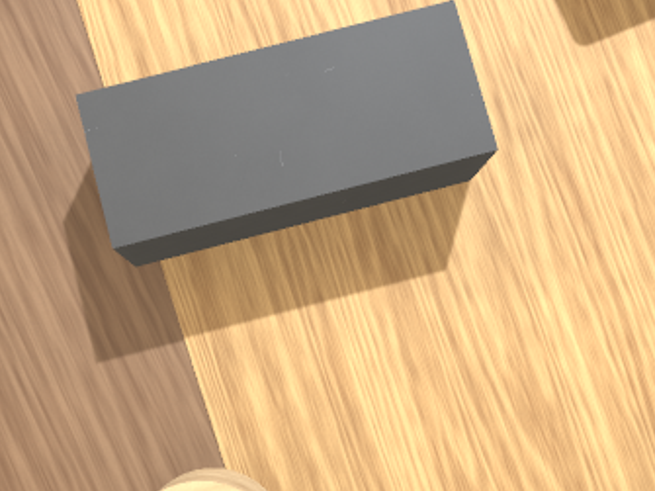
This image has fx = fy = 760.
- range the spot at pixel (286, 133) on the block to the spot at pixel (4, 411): 11.3 cm
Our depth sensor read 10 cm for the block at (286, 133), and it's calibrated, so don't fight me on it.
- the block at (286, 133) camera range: 10 cm
